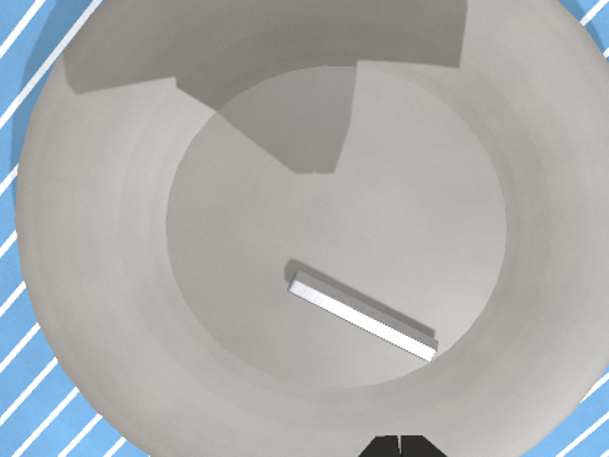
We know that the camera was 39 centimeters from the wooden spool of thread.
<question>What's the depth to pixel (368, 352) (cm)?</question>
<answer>25.3 centimeters</answer>
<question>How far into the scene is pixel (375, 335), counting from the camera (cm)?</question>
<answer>24.4 centimeters</answer>
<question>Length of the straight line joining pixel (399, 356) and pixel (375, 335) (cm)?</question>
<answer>1.7 centimeters</answer>
